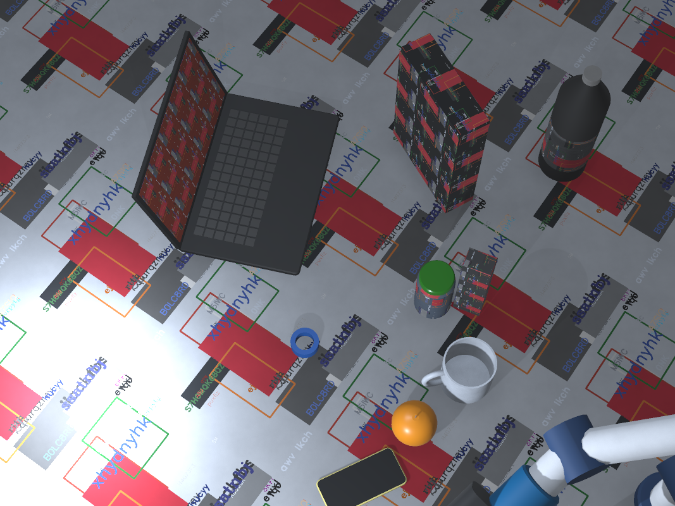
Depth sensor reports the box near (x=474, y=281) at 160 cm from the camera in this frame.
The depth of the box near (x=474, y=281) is 160 cm.
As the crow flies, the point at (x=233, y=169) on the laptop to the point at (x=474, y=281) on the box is 40 cm.
